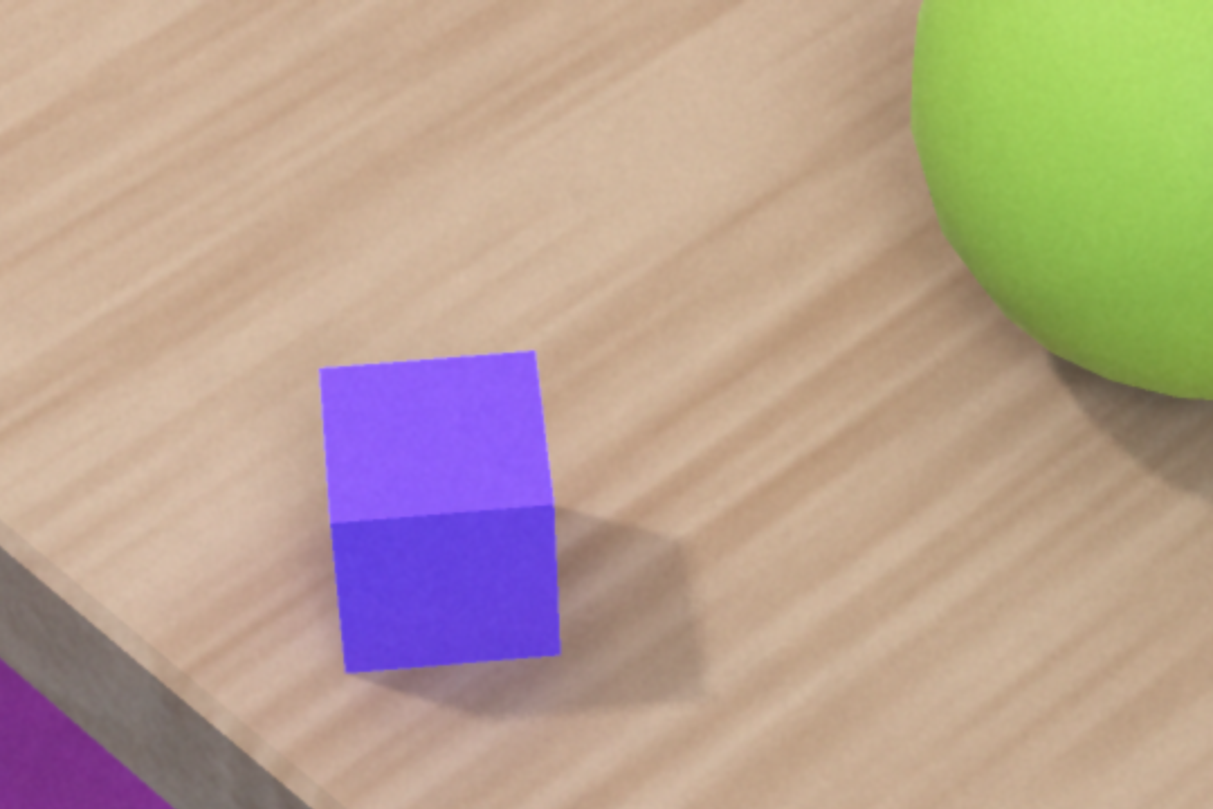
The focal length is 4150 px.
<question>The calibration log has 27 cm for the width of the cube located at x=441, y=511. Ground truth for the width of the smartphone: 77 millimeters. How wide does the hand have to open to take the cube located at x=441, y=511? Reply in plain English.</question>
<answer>Roughly 27 millimeters. The 27 cm figure must have the wrong number or unit.</answer>
